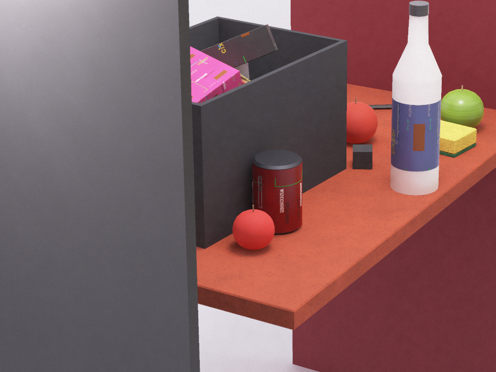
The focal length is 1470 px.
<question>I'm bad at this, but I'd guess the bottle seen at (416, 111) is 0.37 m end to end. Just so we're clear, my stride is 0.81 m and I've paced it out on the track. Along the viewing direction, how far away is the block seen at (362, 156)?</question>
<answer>2.41 m</answer>
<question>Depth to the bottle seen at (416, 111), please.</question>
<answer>2.26 m</answer>
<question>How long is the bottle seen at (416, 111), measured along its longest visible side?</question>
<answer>0.31 m</answer>
